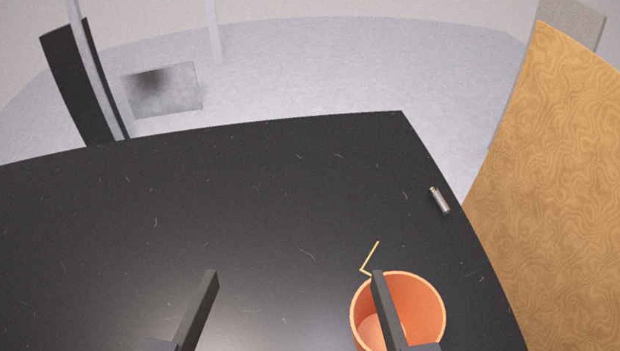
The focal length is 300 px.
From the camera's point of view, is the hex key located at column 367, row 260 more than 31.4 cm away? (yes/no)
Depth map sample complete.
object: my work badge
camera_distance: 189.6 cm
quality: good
yes
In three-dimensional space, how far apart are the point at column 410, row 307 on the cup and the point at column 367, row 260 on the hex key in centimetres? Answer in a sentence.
The straight-line distance between the point at column 410, row 307 on the cup and the point at column 367, row 260 on the hex key is 9.6 cm.
